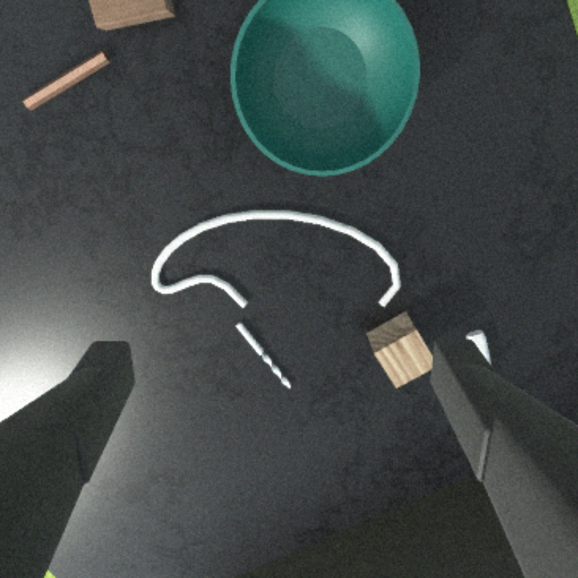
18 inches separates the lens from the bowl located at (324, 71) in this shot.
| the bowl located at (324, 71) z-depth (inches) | 18 |
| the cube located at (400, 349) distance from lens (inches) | 20 |
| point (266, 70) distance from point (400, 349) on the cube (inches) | 10 |
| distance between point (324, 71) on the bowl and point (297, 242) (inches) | 6 |
